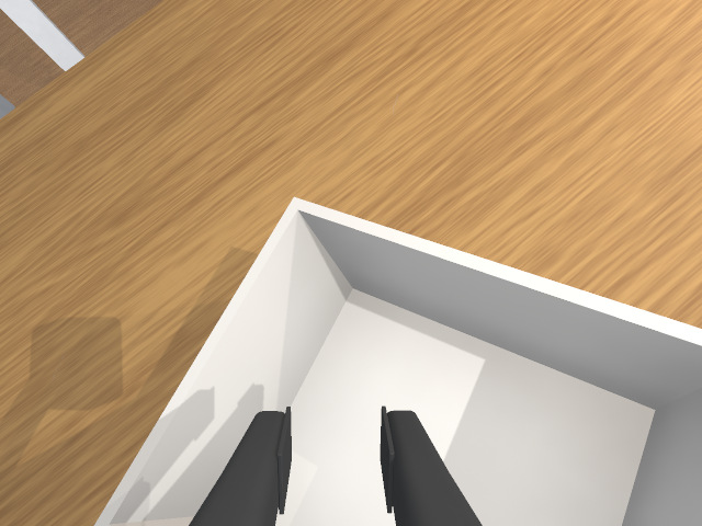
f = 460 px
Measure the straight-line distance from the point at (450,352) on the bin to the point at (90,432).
19.6 centimetres
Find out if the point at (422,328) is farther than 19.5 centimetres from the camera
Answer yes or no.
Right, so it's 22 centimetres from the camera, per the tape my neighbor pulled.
Yes
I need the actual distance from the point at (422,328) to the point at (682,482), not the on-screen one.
11.3 centimetres
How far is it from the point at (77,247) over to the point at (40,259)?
3.1 centimetres
